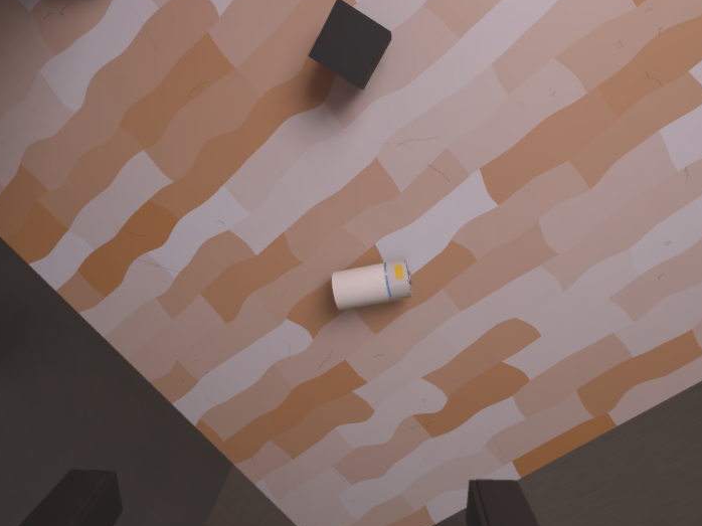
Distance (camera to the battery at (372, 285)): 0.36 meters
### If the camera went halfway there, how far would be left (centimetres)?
That comes to 18 cm.

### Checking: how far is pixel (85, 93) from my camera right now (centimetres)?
The camera is 36.3 cm from pixel (85, 93).

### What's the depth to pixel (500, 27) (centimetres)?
The depth is 32.4 cm.

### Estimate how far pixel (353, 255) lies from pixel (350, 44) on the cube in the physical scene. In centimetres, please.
15.7 cm

